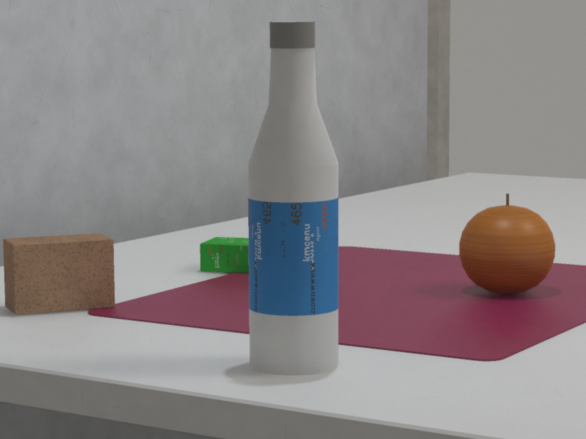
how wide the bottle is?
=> 59 mm
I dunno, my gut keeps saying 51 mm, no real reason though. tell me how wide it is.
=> 59 mm
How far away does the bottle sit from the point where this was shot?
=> 1108 mm
